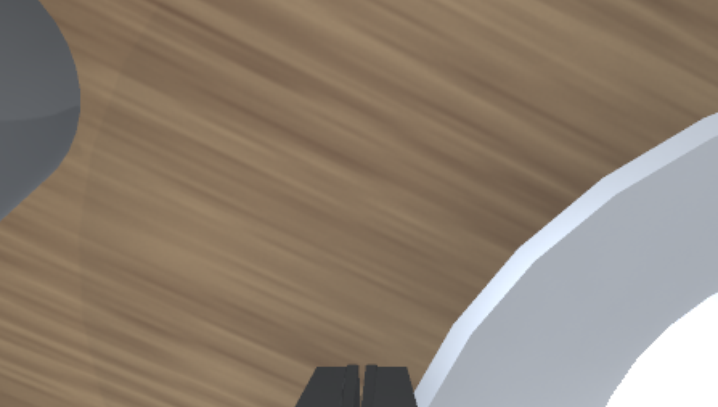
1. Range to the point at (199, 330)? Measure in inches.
~6.2in
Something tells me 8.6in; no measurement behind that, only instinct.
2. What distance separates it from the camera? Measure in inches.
~6.2in
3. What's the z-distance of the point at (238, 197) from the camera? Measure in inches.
~5.8in
